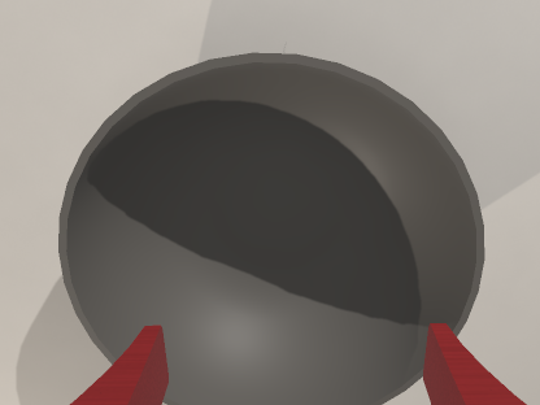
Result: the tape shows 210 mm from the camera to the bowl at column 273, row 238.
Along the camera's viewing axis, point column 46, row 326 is 236 mm out.
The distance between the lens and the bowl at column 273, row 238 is 210 mm.
